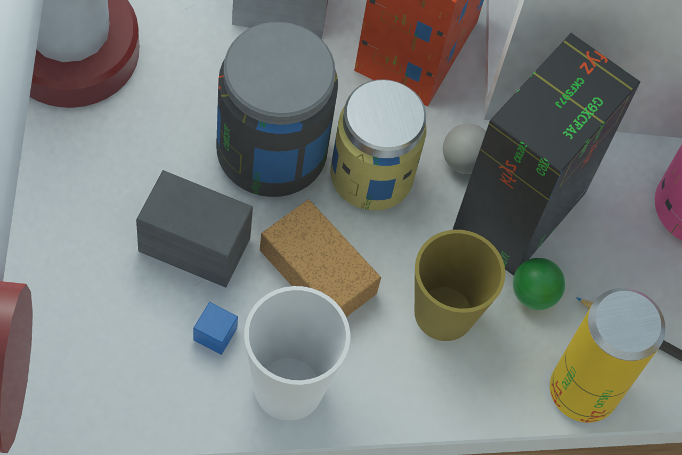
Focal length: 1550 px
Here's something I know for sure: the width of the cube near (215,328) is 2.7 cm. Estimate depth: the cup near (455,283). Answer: Approximately 116.1 cm
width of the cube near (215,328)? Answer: 2.7 cm
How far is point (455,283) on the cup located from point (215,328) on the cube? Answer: Approximately 18.5 cm
